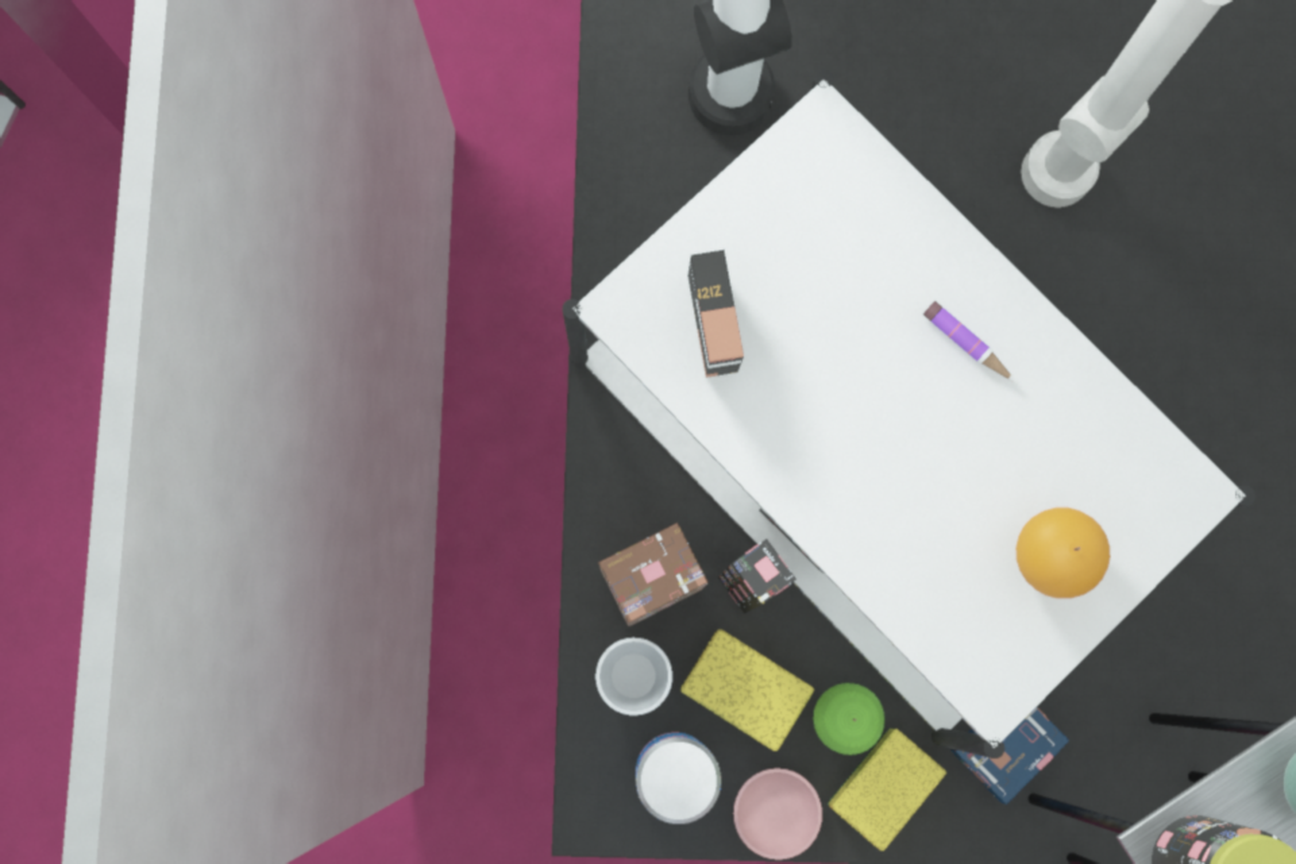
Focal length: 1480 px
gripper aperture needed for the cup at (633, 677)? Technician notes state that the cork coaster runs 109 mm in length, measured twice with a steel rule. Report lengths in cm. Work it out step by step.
Distance ≈ 136.6 cm
Opposite edges: (597, 676), (671, 676)
Size in pixels = 671 − 597 = 74 px
Real size = distance × size in pixels / focal length = 136.6 × 74 / 1480 = 6.8 cm
